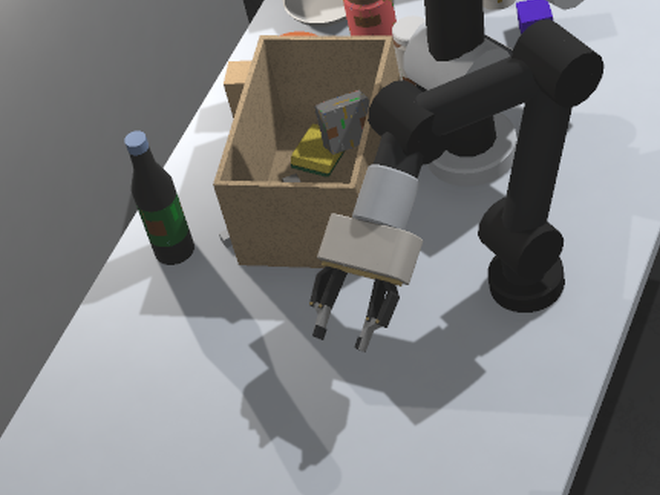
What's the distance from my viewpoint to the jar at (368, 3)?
275 centimeters.

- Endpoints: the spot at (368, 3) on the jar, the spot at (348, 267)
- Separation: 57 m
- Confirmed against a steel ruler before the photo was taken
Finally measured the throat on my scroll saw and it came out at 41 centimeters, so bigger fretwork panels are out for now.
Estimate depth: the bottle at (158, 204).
254 centimeters.

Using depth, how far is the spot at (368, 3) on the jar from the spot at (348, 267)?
Roughly 57 centimeters. The 57 m figure must have the wrong number or unit.

